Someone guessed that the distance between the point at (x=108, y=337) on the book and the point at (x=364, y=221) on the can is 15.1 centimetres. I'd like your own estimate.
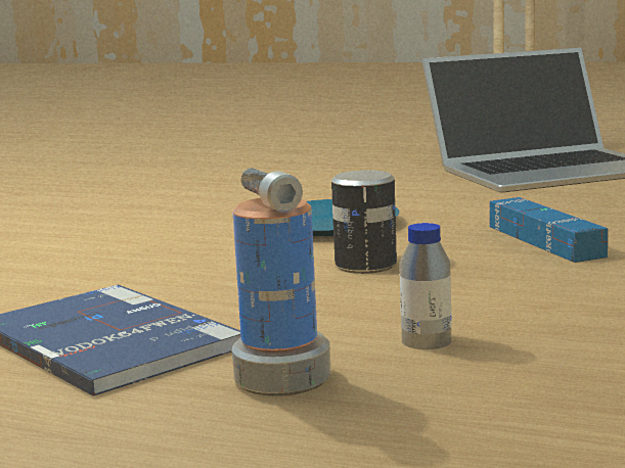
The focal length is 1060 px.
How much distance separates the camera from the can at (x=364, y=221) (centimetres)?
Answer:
Roughly 121.9 centimetres.
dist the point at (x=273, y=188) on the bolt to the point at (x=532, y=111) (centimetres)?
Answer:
Roughly 113.5 centimetres.
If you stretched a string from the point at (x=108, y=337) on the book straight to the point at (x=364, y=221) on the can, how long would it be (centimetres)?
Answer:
Roughly 34.3 centimetres.
